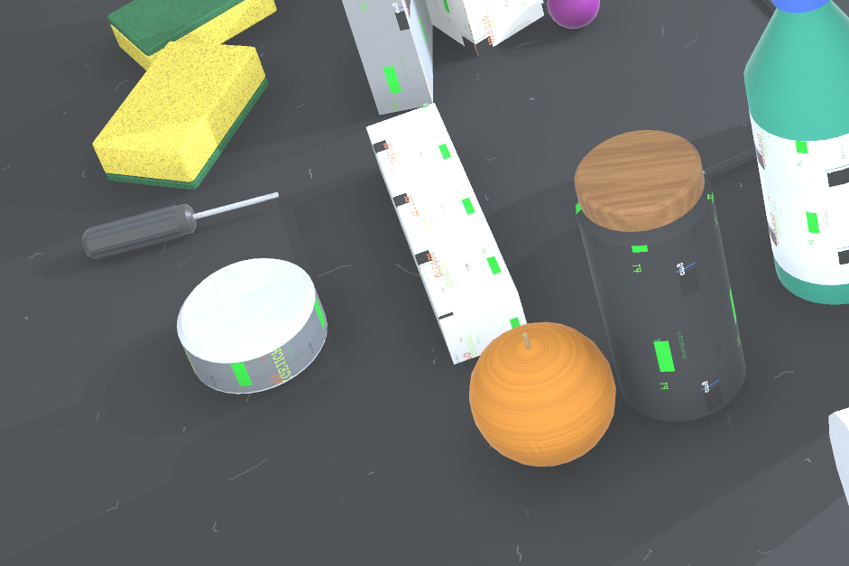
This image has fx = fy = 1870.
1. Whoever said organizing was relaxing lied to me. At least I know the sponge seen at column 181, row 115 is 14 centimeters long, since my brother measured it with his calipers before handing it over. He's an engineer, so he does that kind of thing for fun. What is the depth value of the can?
124 centimeters
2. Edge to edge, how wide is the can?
9.5 centimeters
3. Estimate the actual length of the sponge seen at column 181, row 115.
14 centimeters
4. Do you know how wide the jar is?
7.5 centimeters
